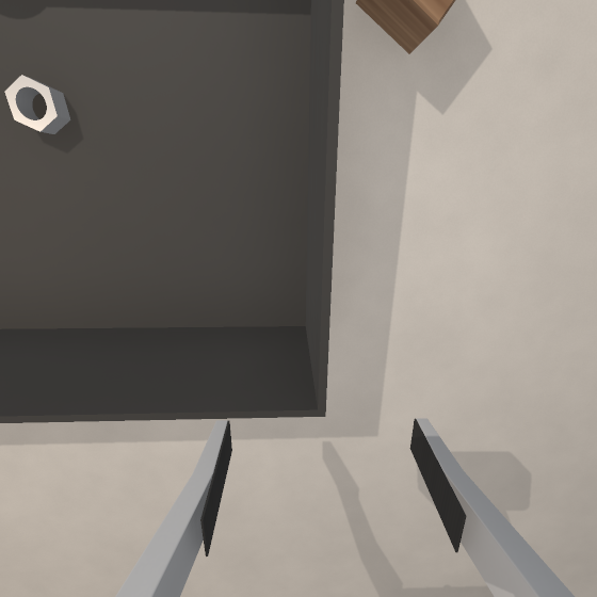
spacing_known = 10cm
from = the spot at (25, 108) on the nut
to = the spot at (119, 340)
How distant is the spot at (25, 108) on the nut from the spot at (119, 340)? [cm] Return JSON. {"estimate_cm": 10}
